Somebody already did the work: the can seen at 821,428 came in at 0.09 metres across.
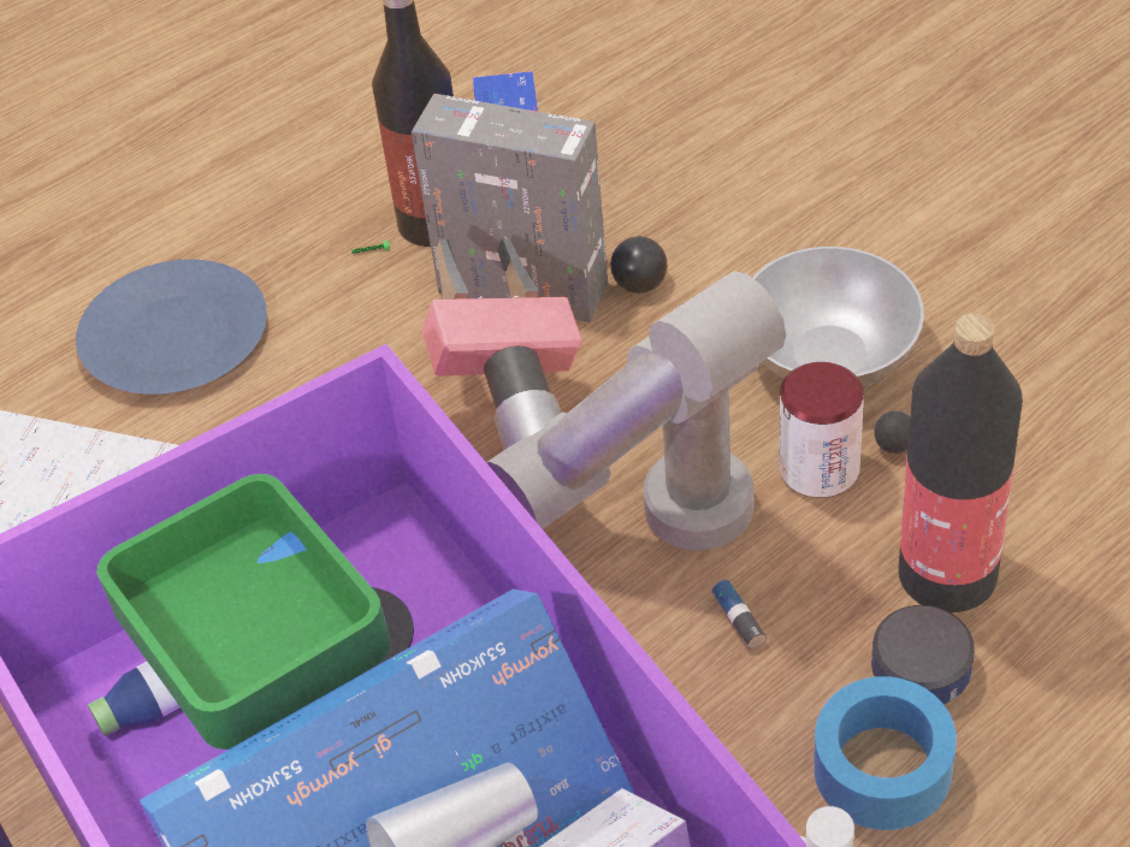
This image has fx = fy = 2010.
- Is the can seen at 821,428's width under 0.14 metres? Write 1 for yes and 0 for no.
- 1
